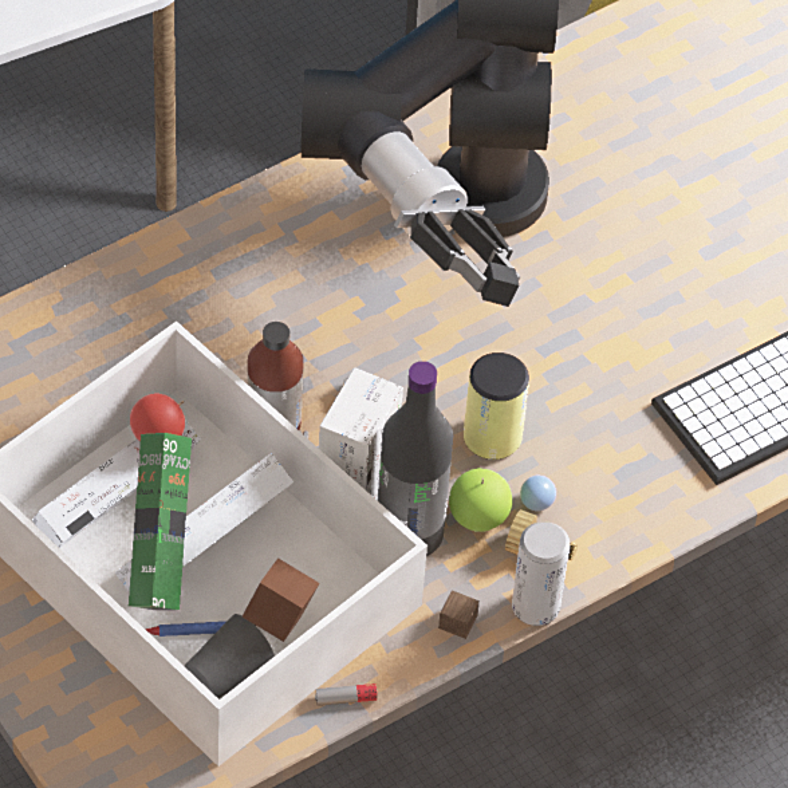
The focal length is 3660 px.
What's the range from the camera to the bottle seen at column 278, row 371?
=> Around 4.01 m
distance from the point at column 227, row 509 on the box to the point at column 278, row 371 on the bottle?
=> Around 0.17 m
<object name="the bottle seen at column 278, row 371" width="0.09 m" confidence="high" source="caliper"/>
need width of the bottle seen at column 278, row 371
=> 0.09 m
